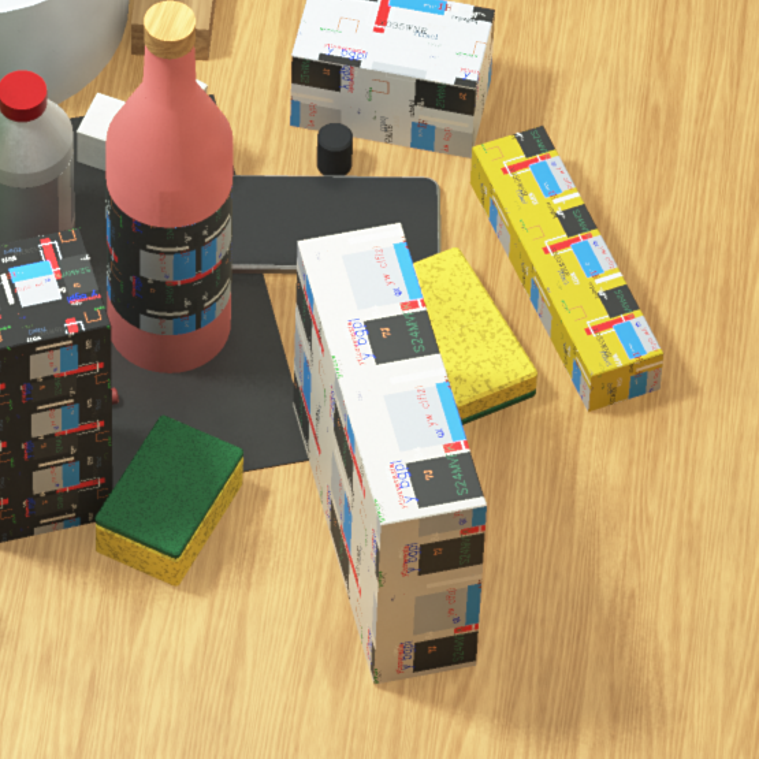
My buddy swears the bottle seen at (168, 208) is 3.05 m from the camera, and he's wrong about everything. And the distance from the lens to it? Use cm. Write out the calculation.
Actual span ≈ 7.4 cm
Endpoints: (107, 187), (231, 187)
Span in the image = 231 - 107 = 124 px
Focal length ≈ 6900 px
Distance from the camera = focal length · actual span / span in the image = 6900 · 7.4 / 124 = 411.8 cm
